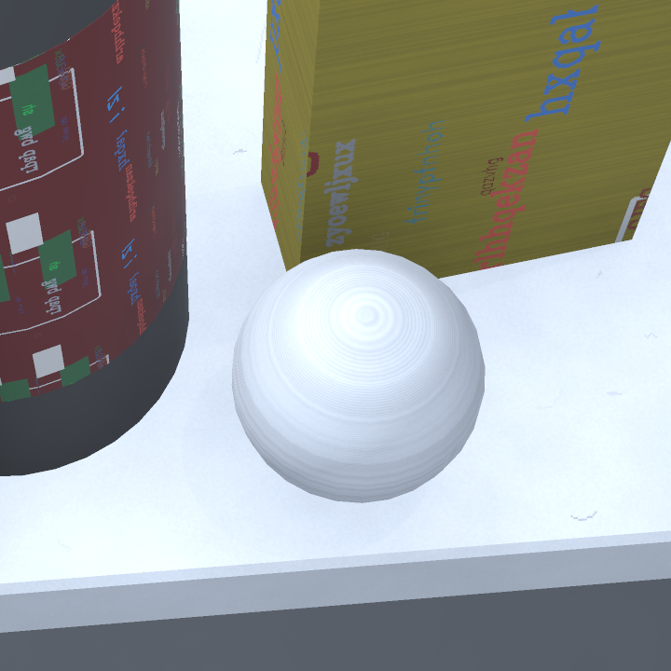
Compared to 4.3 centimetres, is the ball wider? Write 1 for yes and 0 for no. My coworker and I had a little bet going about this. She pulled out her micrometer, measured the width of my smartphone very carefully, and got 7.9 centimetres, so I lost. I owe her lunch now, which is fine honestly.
1.
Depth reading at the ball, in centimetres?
37.7 centimetres.
